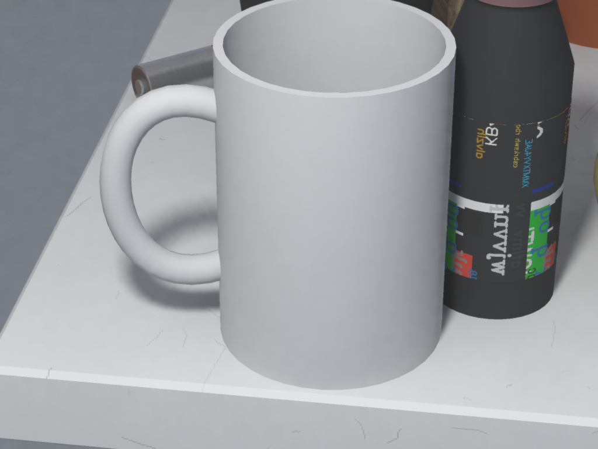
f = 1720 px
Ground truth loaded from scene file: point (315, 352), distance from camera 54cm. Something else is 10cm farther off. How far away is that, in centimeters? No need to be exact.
64cm

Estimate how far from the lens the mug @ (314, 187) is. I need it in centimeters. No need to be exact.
51cm

